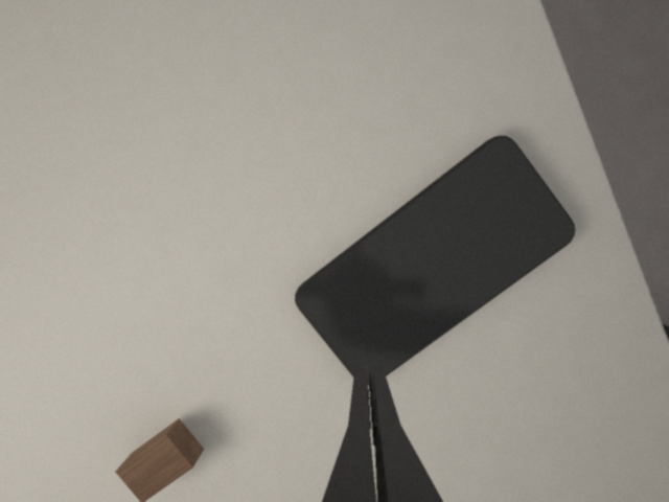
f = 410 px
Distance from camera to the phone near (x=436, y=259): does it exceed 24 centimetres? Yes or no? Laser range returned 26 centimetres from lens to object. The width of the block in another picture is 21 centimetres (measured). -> Yes
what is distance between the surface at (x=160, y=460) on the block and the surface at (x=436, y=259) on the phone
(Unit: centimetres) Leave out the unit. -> 22
